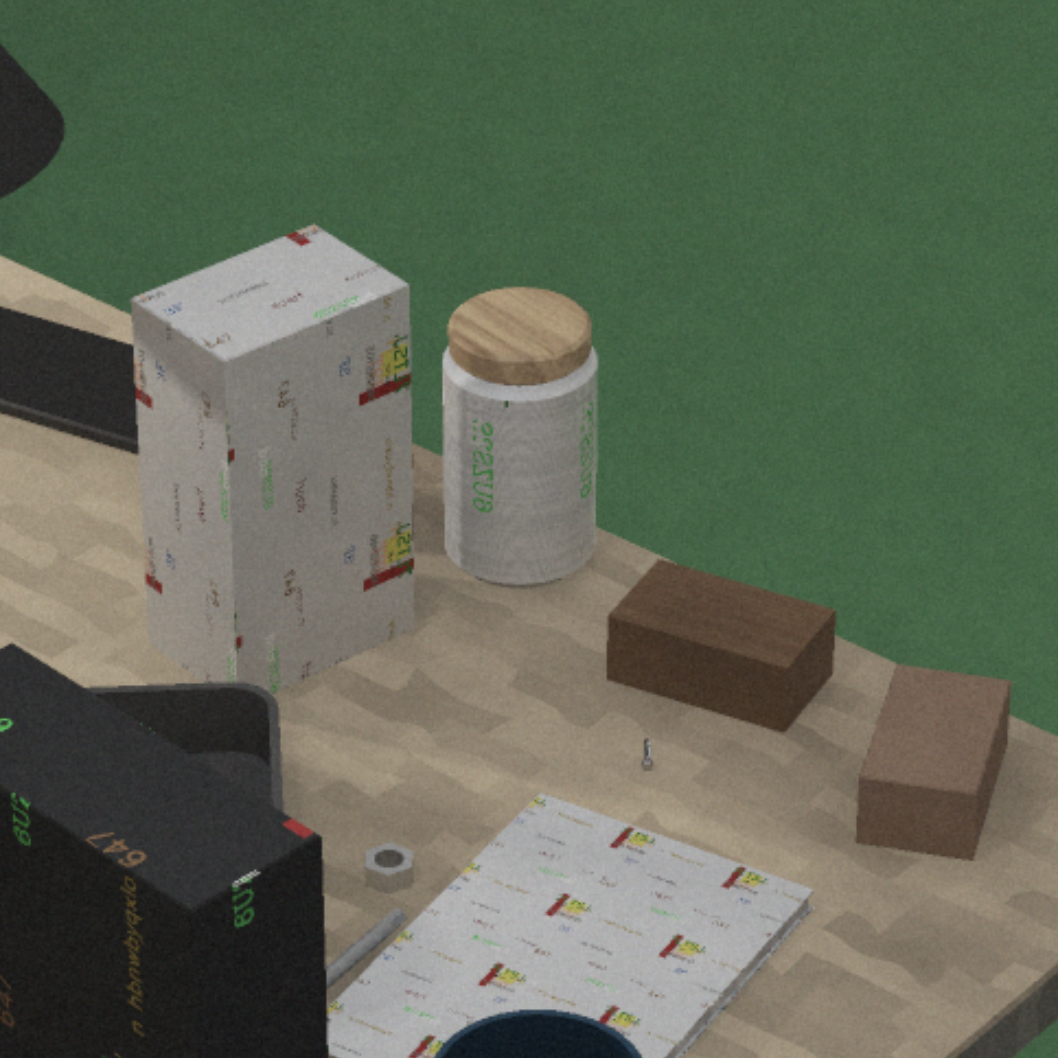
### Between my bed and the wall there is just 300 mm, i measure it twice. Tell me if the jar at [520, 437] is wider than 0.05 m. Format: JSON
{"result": true}

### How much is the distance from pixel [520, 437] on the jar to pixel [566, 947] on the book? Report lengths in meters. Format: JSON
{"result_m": 0.28}

